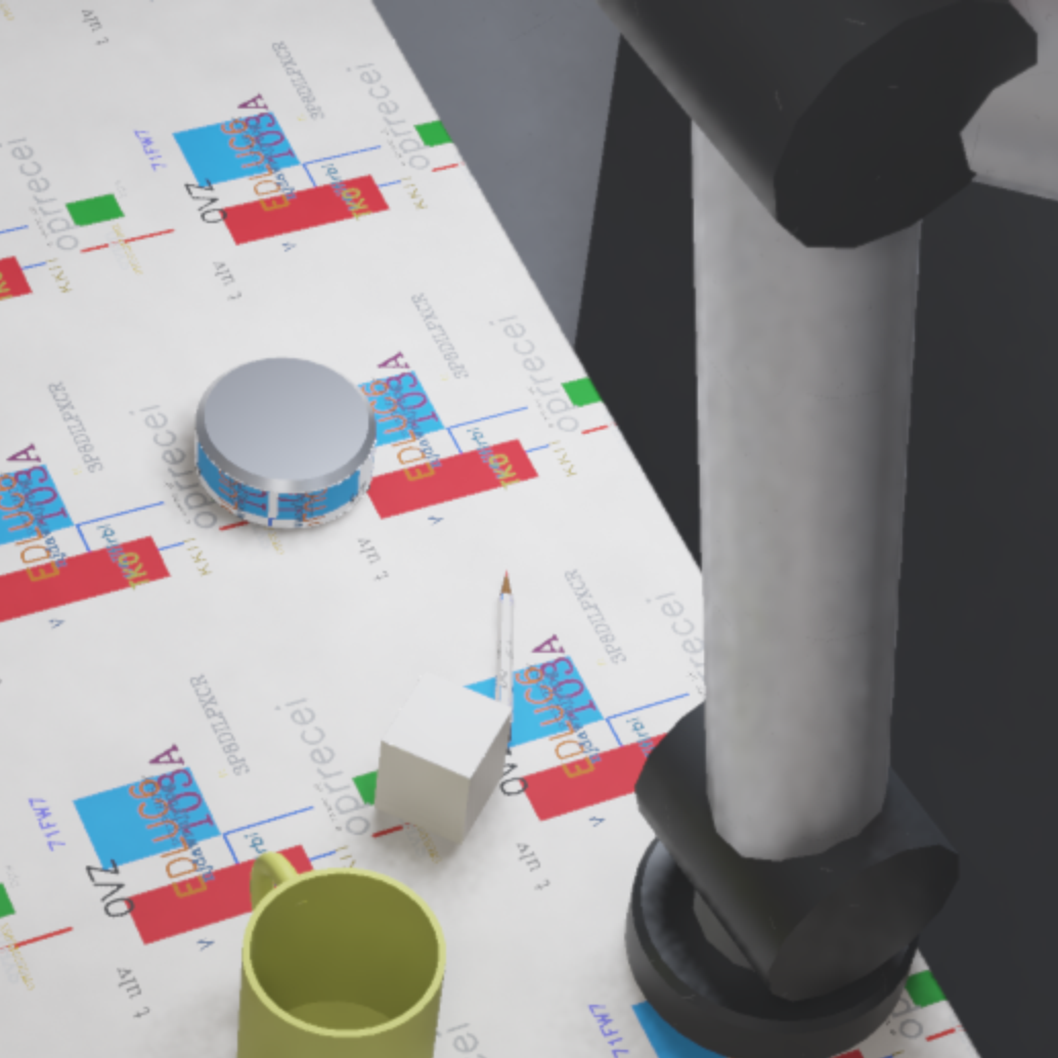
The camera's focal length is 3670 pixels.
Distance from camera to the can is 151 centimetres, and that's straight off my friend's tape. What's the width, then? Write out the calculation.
Depth = 151.0 cm (given)
Edge pixels: (195, 442), (375, 442)
Size in pixels = 375 - 195 = 180 px
Real size = depth · size in pixels / focal length = 151.0 · 180 / 3670 = 7.4 cm
